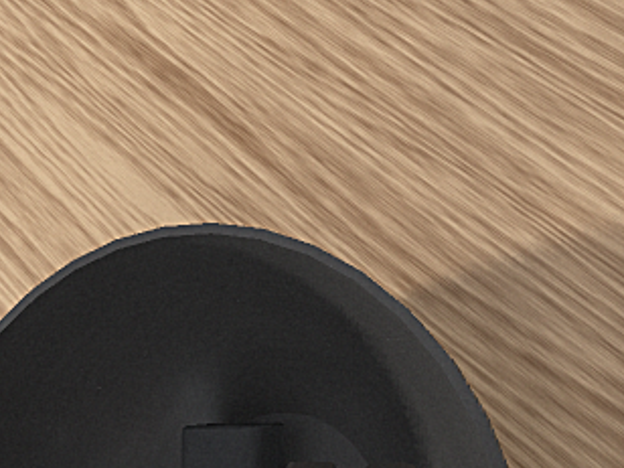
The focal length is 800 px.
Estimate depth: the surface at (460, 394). approximately 19cm
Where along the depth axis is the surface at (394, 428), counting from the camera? approximately 26.1cm
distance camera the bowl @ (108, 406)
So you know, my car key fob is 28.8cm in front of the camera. approximately 28.1cm
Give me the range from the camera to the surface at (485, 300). approximately 26.7cm
